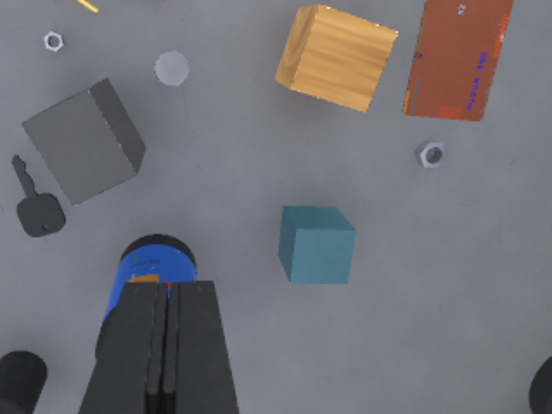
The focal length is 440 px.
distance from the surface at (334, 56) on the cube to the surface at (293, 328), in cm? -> 19.9
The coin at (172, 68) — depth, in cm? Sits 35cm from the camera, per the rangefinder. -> 35
